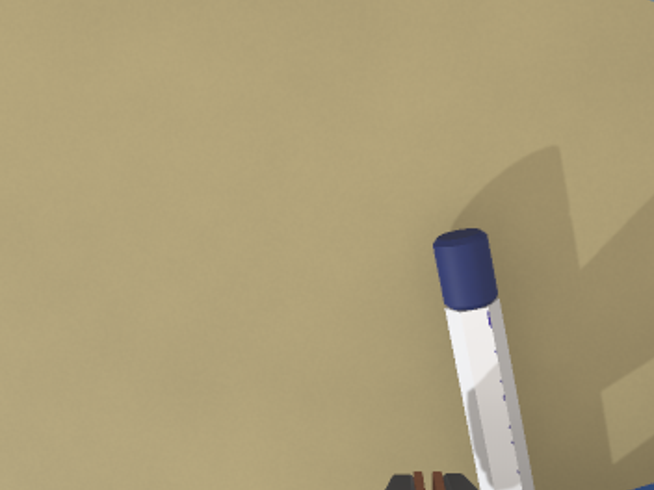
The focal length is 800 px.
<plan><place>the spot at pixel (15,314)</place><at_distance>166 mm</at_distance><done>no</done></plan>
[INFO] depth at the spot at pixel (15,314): 161 mm
